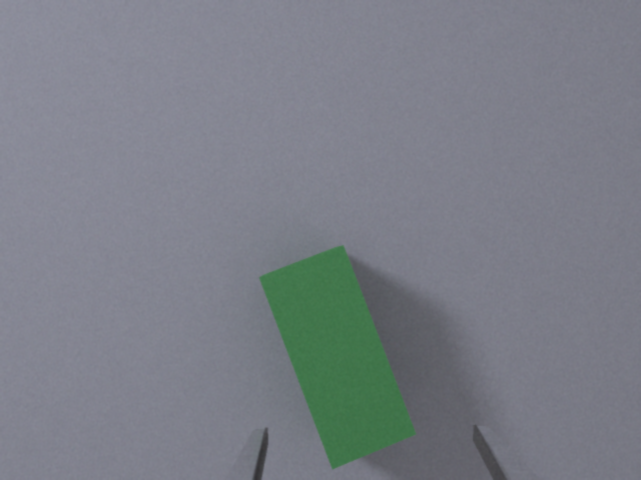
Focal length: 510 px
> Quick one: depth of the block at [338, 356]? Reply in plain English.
The block at [338, 356] sits about 17 centimetres away.
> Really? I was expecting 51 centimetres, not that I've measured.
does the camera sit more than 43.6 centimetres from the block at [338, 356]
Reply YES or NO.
NO.
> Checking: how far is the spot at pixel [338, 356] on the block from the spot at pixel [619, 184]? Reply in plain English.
Roughly 13.8 centimetres in a straight line.
